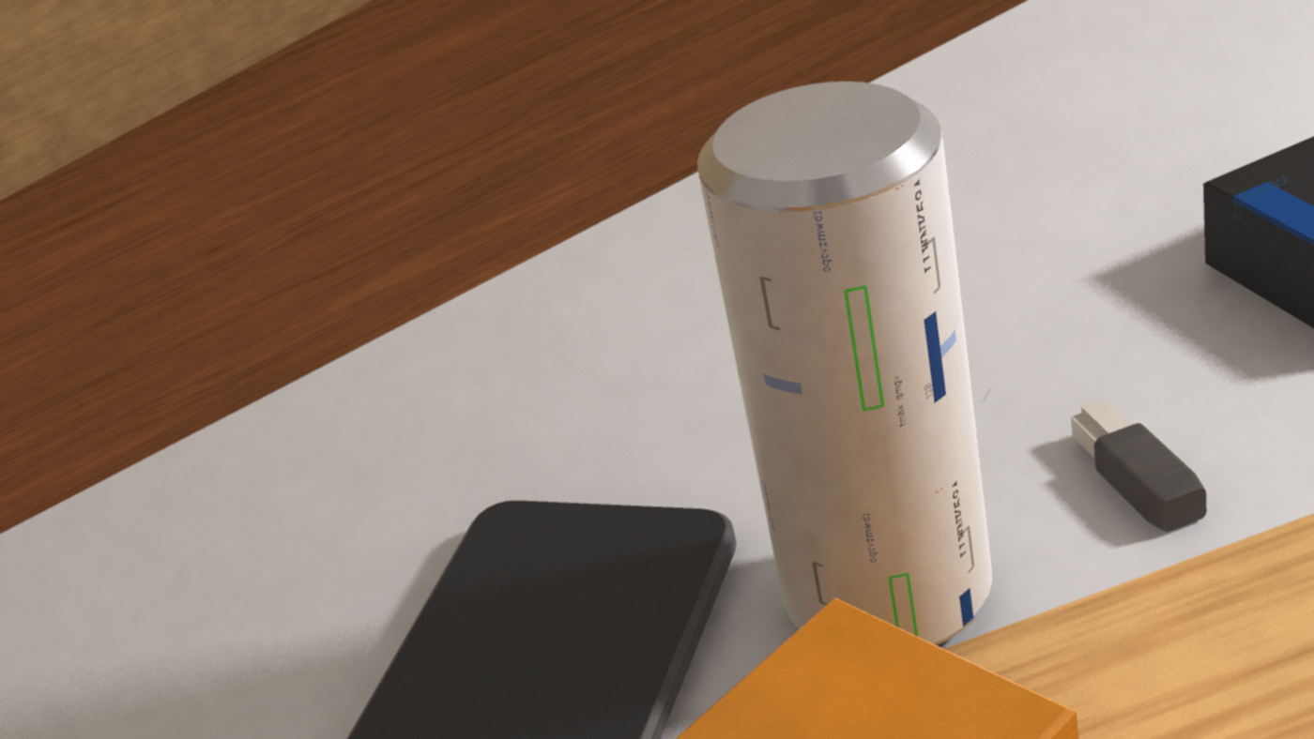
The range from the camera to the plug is 47.4 centimetres.
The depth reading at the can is 39.4 centimetres.
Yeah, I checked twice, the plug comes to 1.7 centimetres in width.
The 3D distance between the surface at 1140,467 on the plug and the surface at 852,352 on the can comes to 11.8 centimetres.
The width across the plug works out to 1.7 centimetres.
